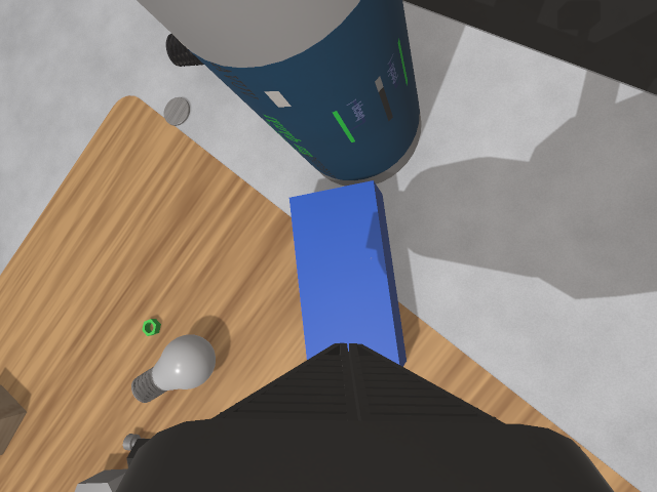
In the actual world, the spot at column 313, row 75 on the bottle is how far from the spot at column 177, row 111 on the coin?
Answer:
It's about 19.1 centimetres.
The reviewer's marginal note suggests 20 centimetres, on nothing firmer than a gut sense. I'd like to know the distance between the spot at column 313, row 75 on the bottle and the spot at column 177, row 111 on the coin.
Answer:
My estimate is 19.1 centimetres.
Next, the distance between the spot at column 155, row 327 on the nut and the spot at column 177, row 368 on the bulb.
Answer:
Around 4.8 centimetres, point to point.
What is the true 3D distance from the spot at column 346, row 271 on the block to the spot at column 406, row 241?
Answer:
4.4 centimetres
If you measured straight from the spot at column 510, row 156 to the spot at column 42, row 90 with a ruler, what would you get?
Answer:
34.4 centimetres or so.
